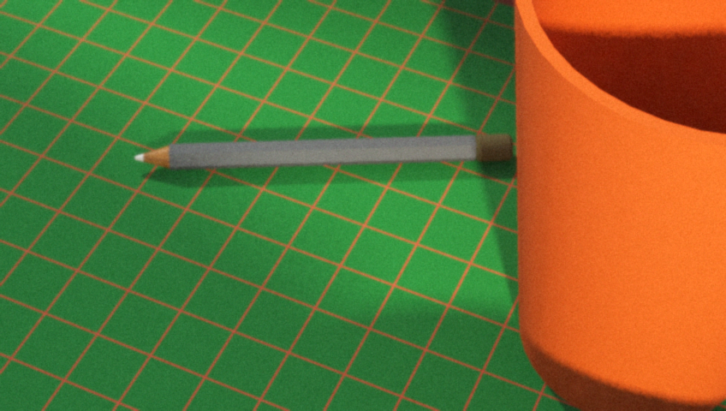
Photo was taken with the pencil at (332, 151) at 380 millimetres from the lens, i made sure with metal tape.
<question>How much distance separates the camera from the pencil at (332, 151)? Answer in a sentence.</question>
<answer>The scene depth at the pencil at (332, 151) is 380 millimetres.</answer>
